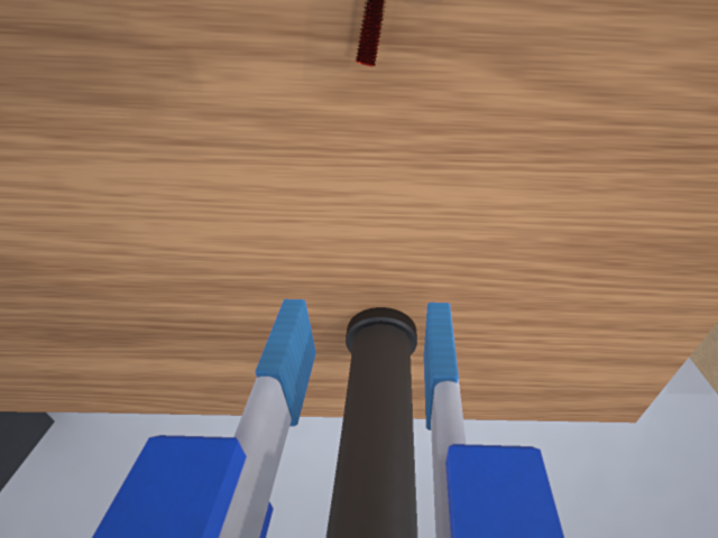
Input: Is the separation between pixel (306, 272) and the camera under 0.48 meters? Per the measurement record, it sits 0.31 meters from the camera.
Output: yes
